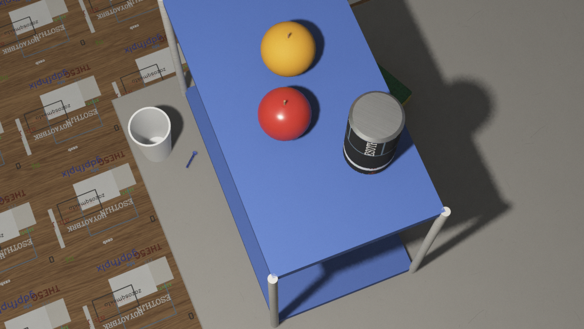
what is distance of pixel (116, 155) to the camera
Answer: 240 centimetres
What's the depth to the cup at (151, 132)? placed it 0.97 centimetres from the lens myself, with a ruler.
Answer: I think there's been a mix-up: it looks like 154.9 centimetres, not 0.97 centimetres.
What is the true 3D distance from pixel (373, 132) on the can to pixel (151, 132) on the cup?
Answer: 56 centimetres
